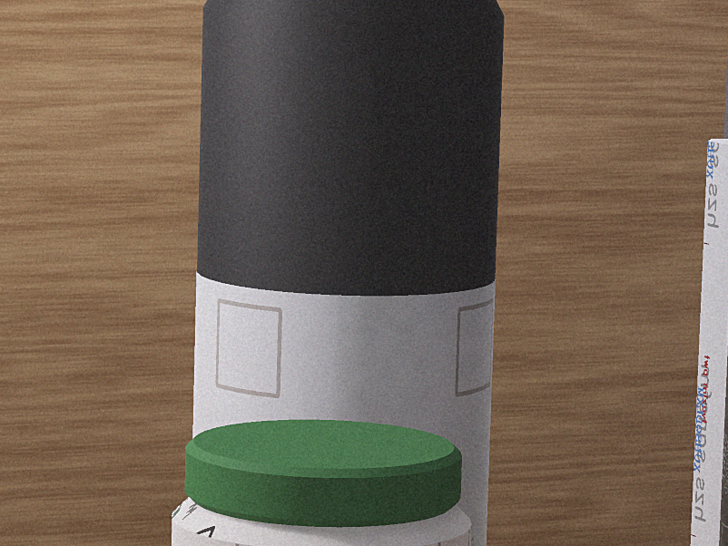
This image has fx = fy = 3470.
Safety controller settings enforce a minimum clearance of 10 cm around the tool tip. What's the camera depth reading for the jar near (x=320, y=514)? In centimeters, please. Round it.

87

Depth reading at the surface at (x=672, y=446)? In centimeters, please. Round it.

270

